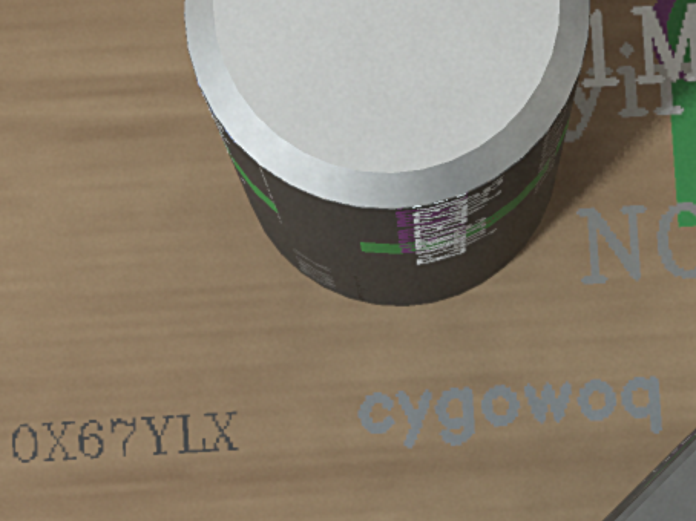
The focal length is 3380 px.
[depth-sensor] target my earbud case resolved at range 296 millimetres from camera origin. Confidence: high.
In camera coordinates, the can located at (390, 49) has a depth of 437 millimetres.
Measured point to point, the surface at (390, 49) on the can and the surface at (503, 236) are 84 millimetres apart.
